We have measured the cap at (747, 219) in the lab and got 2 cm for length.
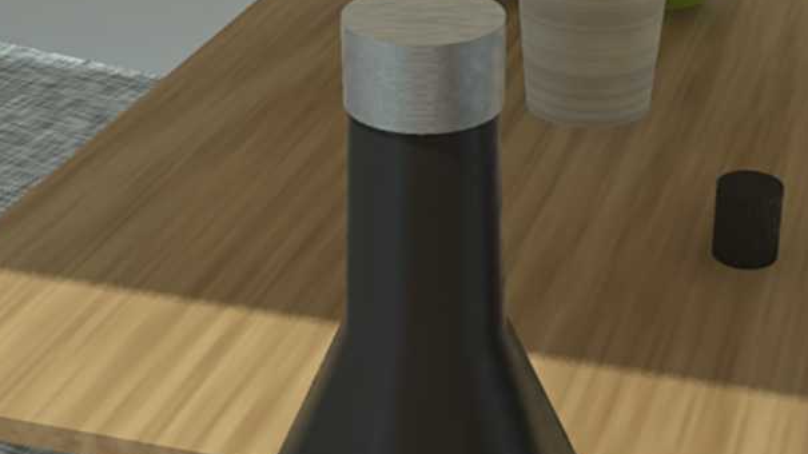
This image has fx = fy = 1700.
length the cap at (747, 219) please 2 cm.
